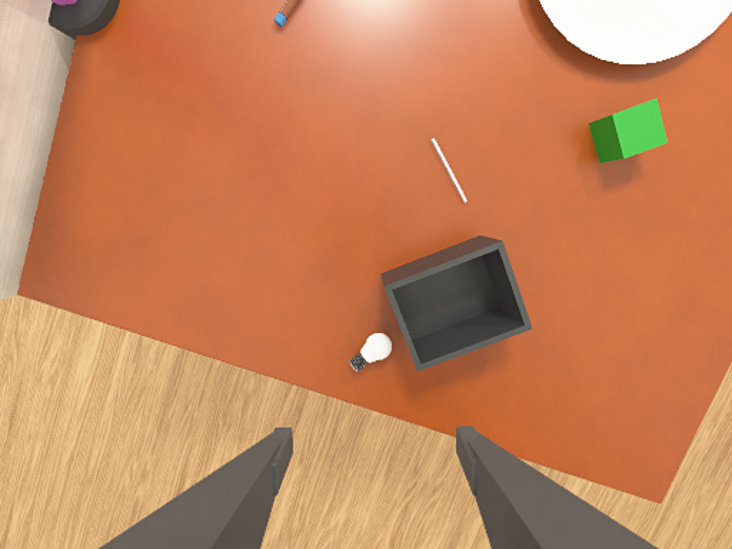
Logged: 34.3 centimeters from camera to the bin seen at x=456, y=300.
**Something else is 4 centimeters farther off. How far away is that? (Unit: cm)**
38.3

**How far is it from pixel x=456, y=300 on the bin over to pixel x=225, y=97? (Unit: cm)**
23.4

